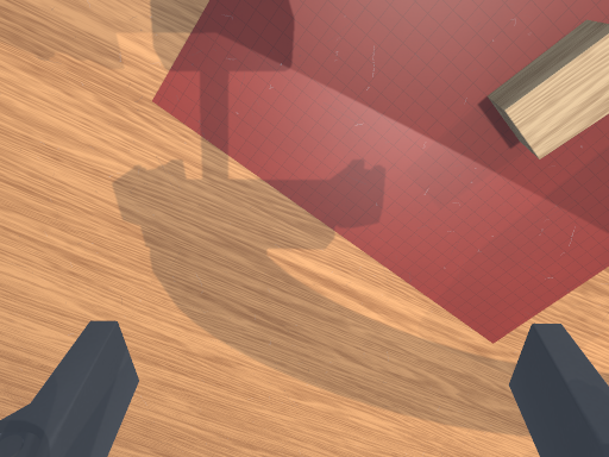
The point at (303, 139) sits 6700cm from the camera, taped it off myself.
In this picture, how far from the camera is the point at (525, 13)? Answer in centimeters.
around 22.6cm
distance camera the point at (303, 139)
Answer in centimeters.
About 26.9cm, going by the photo. Is 6700cm a typo?
